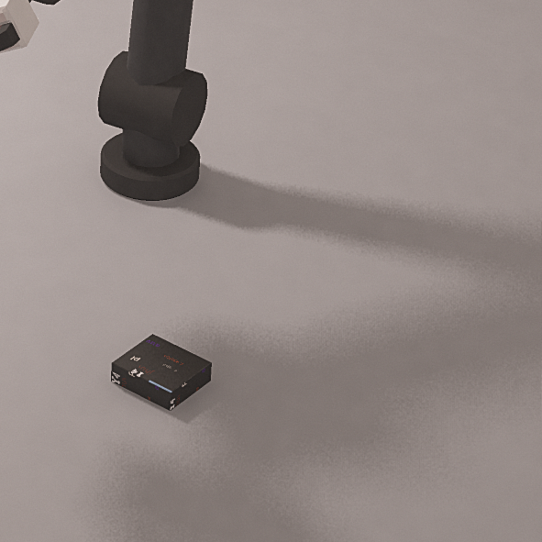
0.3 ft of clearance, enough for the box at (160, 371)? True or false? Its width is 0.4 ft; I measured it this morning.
false
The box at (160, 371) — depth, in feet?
12.1 ft
